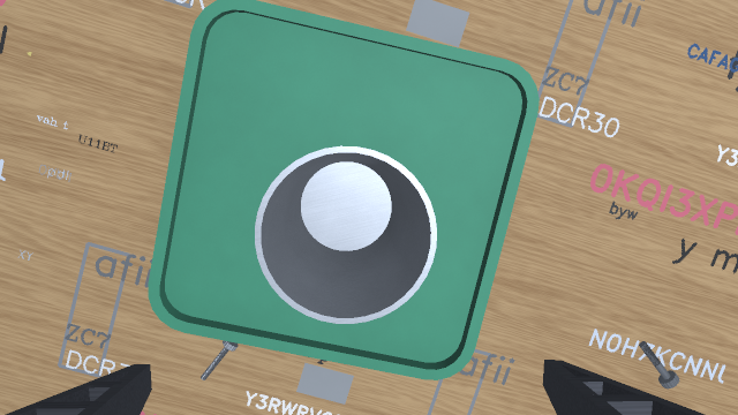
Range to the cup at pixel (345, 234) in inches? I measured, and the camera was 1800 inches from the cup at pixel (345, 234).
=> I think there's been a mix-up: it looks like 15.2 inches, not 1800 inches.
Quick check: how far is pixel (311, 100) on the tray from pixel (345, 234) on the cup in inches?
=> 3.3 inches
